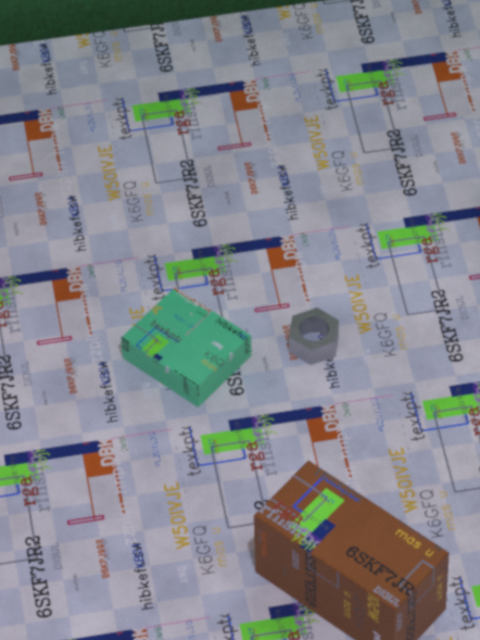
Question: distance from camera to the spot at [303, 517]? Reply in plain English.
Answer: The range from the camera to the spot at [303, 517] is 7.5ft.

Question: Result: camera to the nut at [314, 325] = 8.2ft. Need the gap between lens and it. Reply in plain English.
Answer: The distance from the camera to the nut at [314, 325] is 8.2ft.

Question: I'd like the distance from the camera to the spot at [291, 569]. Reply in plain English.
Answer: The range from the camera to the spot at [291, 569] is 7.6ft.

